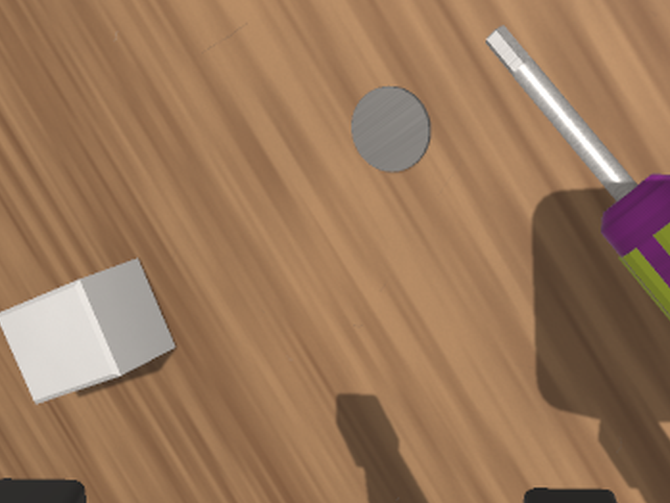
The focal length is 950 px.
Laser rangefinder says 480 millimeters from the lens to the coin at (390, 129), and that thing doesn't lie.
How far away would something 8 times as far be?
3840 millimeters
